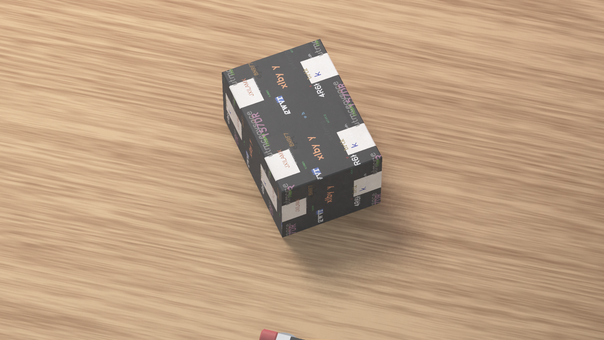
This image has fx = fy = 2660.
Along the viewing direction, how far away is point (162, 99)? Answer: ~2.04 metres
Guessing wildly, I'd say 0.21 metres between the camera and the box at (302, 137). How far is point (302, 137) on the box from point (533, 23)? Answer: ~0.24 metres
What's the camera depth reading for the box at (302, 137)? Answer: ~1.94 metres
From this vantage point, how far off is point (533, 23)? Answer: ~2.08 metres
